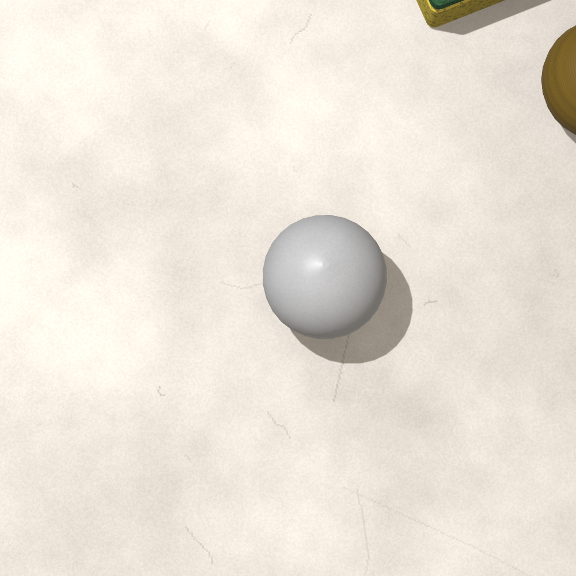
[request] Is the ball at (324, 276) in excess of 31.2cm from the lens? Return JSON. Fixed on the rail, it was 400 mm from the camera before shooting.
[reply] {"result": true}
